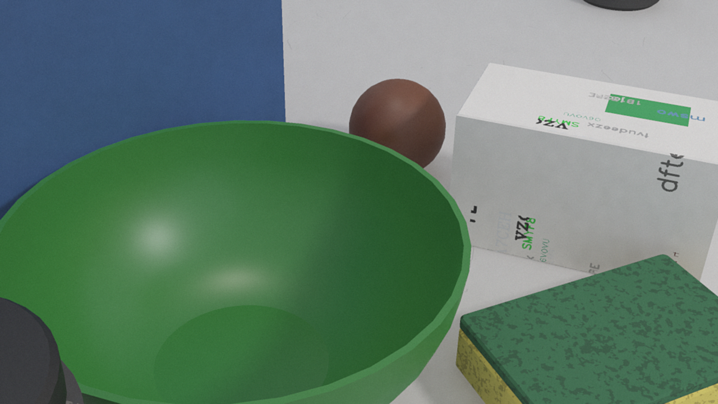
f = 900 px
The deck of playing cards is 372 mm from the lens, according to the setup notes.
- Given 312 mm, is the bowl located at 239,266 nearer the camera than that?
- No.
